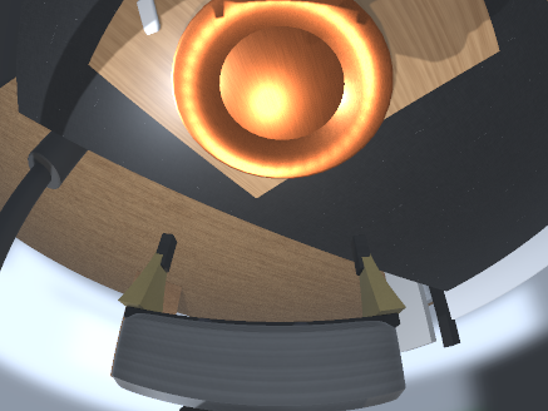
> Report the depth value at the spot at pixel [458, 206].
about 37 cm
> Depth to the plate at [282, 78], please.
about 22.8 cm
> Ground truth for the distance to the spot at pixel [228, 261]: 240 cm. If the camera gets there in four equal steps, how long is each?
60 cm
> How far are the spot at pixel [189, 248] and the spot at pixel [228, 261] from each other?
about 40.6 cm
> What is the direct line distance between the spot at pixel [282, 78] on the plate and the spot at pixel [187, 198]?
about 164.1 cm
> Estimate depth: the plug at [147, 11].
about 16.9 cm
